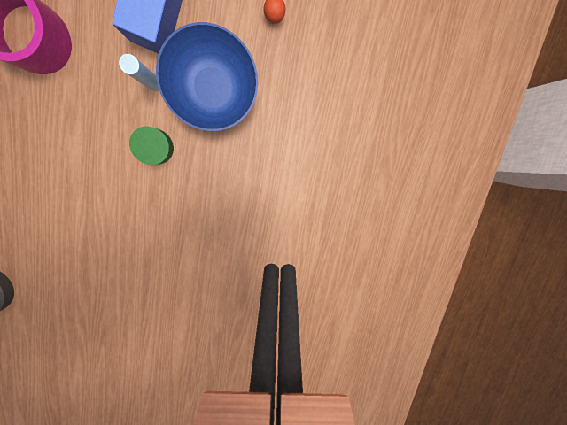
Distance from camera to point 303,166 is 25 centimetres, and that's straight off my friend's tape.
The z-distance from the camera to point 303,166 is 25 centimetres.
